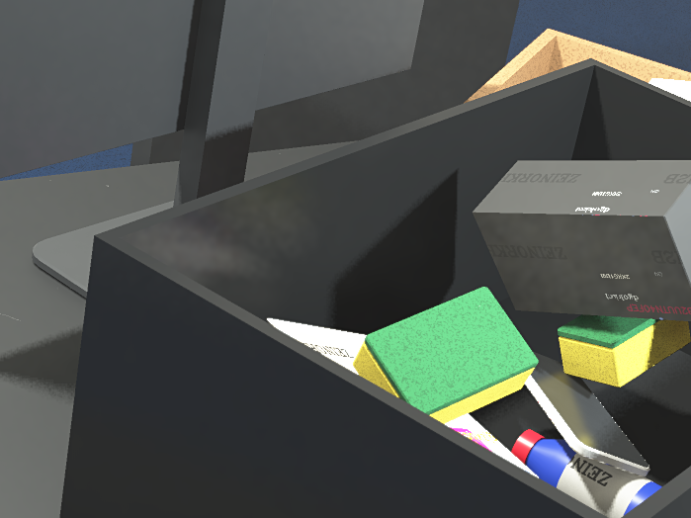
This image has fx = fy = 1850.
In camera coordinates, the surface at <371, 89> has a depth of 116 in.
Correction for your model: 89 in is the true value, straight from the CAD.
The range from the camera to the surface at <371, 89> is 89 in.
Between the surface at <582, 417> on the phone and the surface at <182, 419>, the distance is 10 in.
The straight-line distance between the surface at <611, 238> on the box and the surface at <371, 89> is 49 in.
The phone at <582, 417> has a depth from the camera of 42 in.
